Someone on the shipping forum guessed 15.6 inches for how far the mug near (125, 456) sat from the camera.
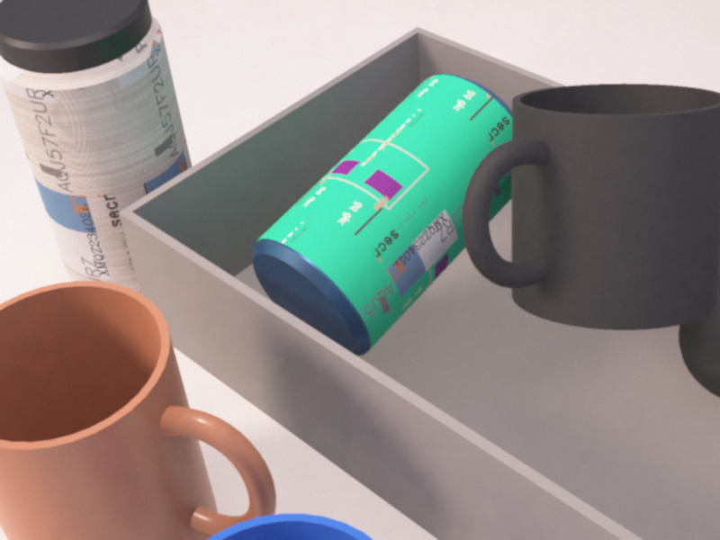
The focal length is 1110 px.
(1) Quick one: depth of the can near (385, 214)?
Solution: Roughly 17.7 inches
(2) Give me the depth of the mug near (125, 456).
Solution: Roughly 14.7 inches
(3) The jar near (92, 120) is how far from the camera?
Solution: Roughly 19.1 inches
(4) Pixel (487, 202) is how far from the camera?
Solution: Roughly 15.6 inches
